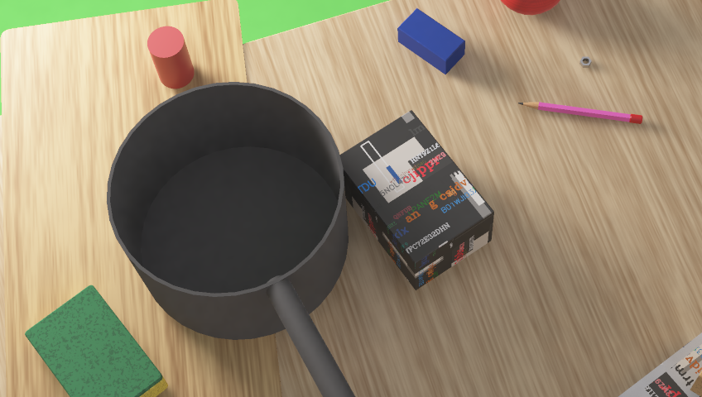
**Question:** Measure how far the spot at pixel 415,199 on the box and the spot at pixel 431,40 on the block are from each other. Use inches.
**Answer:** 7.5 inches

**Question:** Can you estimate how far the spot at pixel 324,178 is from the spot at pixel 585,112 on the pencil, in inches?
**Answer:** 10 inches

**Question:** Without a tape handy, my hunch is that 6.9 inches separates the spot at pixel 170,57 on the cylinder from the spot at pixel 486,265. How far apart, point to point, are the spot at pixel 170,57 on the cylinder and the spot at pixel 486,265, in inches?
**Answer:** 13.8 inches

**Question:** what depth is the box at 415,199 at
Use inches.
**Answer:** 44.3 inches

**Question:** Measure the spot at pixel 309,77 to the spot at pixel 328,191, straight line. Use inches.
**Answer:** 5 inches

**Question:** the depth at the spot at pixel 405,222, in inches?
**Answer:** 43.9 inches

